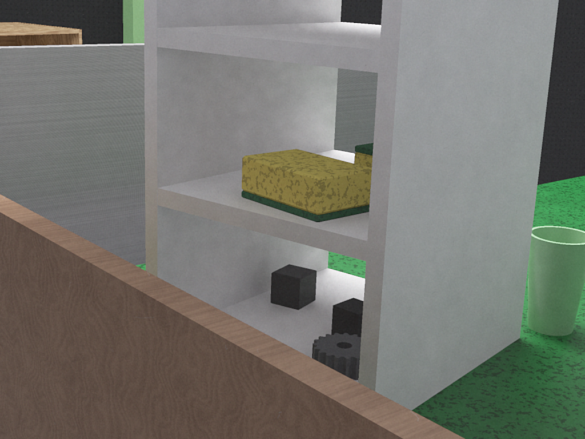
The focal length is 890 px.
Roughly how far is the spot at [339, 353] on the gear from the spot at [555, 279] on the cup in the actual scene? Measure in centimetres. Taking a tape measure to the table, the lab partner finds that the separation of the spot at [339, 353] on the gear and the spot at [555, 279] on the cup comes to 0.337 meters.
33.7cm
